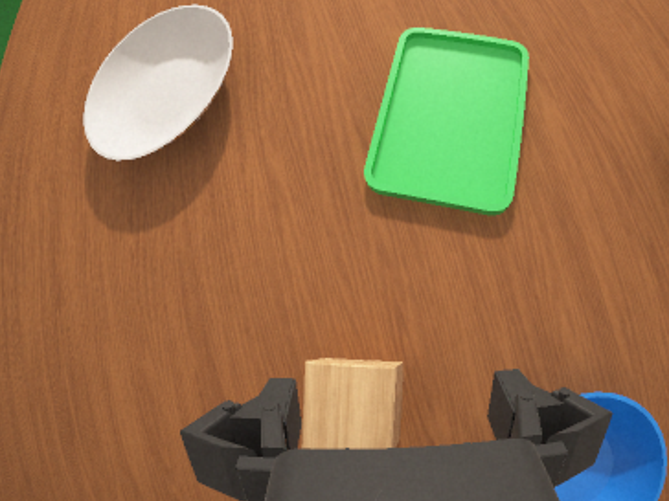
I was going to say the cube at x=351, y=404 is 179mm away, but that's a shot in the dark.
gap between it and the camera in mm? 230mm
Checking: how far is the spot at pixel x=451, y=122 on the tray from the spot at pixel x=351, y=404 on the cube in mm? 213mm
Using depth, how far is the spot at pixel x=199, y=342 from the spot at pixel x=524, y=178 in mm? 275mm
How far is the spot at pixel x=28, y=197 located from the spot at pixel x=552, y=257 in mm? 537mm
